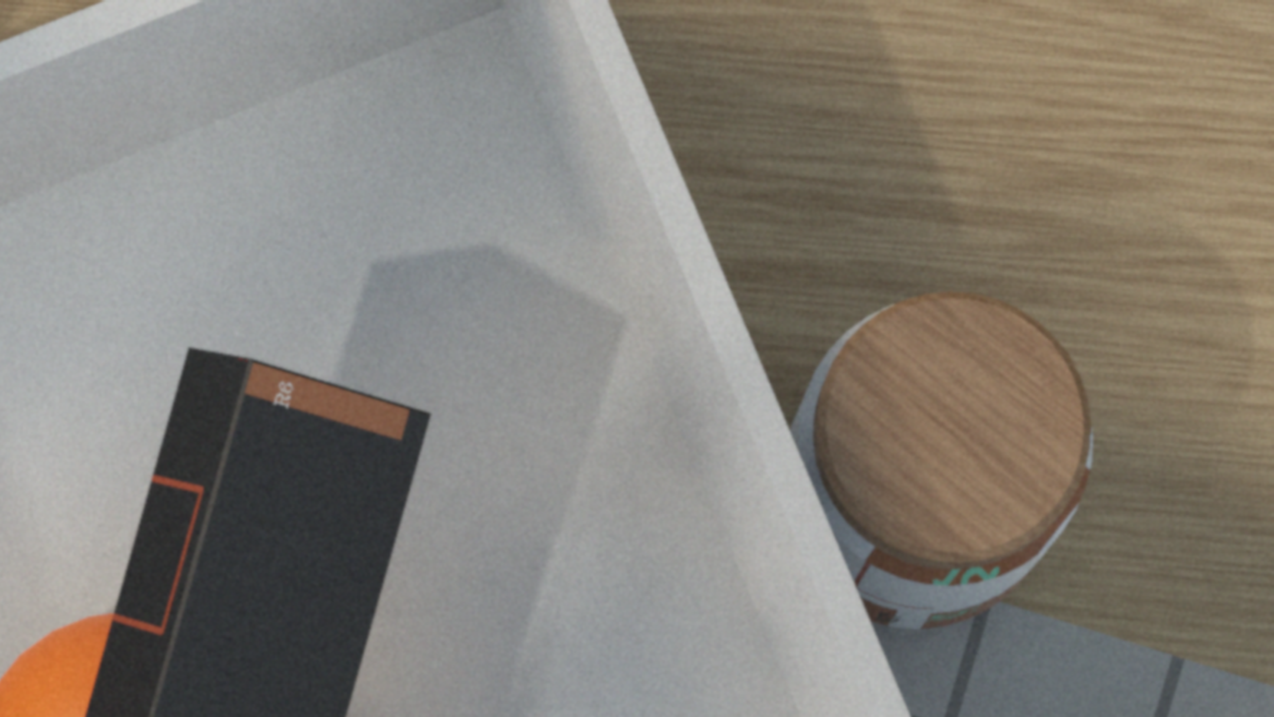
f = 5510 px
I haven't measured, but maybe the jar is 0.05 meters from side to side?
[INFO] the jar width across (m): 0.06
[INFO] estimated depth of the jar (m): 1.23
